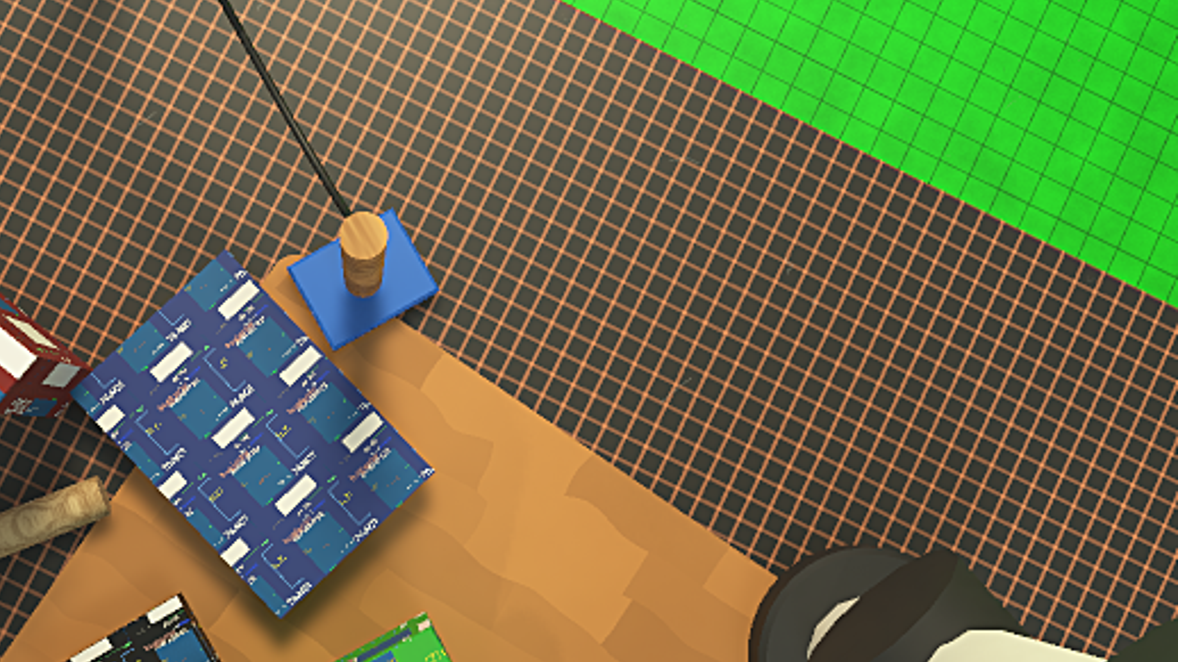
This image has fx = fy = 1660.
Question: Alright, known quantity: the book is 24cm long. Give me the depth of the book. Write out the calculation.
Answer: Physical size ~ 24.0 cm (given)
Edge pixels: (147, 322), (358, 545)
Size in pixels = sqrt((358 - 147)**2 + (545 - 322)**2) = 307 px
Distance from the camera = focal length * physical size / size in pixels = 1660 * 24.0 / 307 = 129.8 cm
